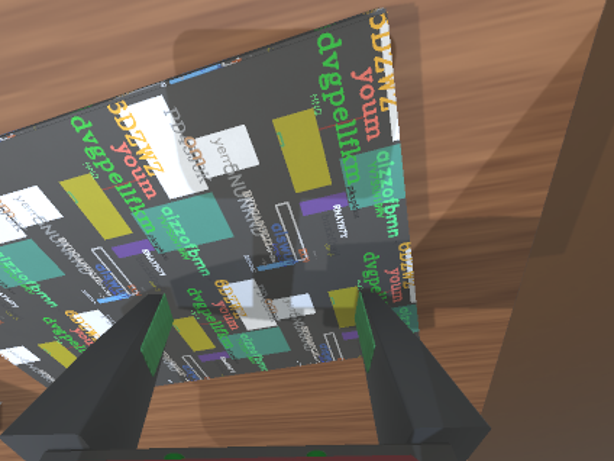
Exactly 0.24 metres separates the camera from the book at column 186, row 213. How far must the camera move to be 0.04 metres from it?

0.2 metres

